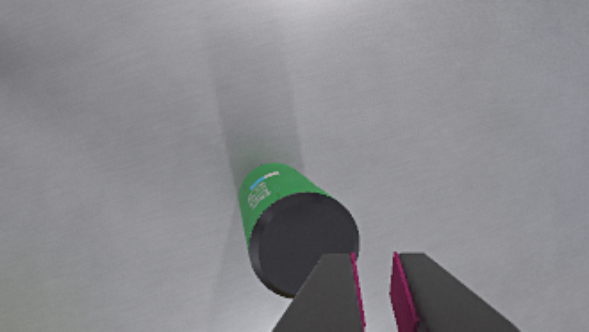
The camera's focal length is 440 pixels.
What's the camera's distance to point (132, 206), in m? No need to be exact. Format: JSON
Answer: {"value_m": 0.31}
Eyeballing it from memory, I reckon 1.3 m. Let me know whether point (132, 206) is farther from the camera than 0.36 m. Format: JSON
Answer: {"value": false}
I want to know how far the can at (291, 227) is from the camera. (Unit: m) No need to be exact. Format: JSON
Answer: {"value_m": 0.19}
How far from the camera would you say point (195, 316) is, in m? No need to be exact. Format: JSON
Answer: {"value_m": 0.33}
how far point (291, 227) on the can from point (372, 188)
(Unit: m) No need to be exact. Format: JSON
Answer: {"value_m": 0.16}
